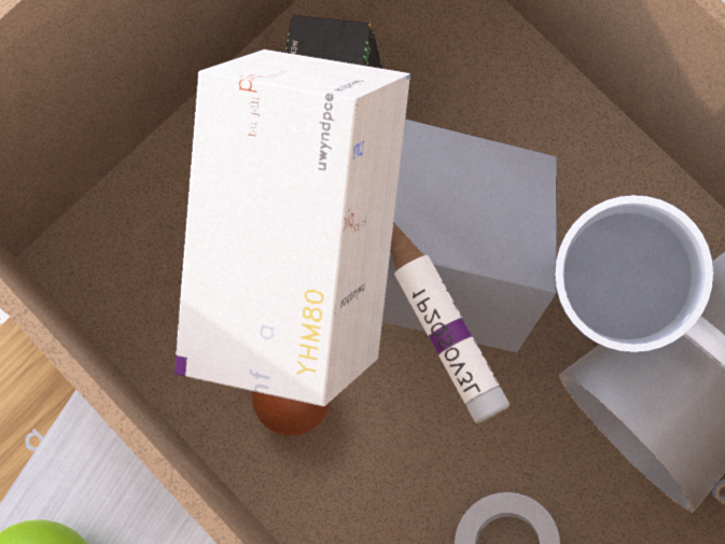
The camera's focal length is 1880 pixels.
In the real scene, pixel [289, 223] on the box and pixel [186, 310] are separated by 61 millimetres, point to point.
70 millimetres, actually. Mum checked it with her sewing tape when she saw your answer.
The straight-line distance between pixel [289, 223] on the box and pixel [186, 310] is 70 millimetres.
